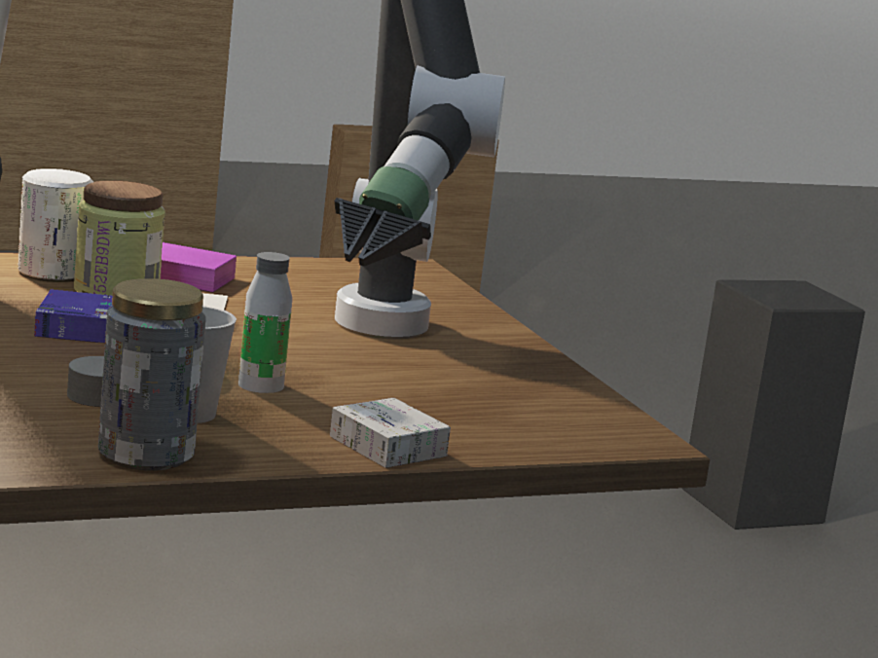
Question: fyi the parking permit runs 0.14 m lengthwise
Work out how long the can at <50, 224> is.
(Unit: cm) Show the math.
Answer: Depth ≈ 184.2 cm
Edge pixels: (38, 280), (59, 169)
Size in the image = √((59 - 38)² + (280 - 169)²) = 113 px
Focal length ≈ 1700 px
Actual size = depth · size in the image / focal length = 184.2 · 113 / 1700 = 12.2 cm
